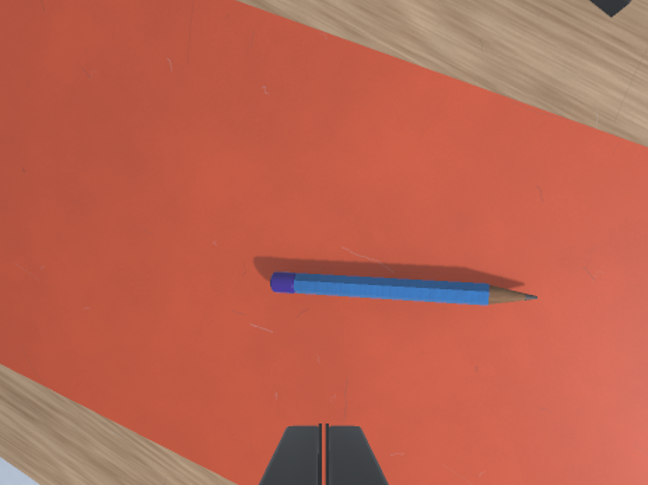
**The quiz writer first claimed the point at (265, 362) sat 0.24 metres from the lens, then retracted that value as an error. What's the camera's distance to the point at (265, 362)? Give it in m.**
0.257 metres

